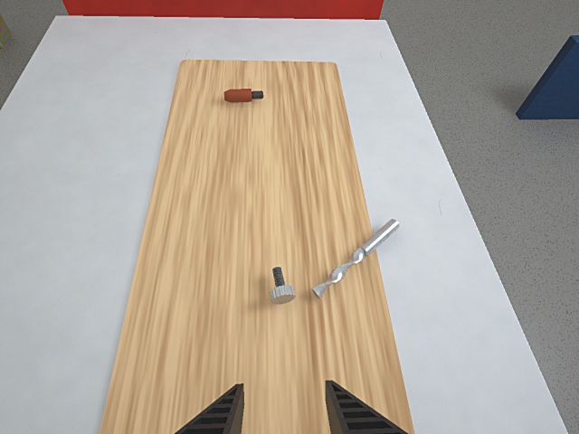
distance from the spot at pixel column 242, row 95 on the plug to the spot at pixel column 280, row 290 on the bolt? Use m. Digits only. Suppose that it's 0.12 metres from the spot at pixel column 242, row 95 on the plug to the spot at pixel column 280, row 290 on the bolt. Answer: 0.12
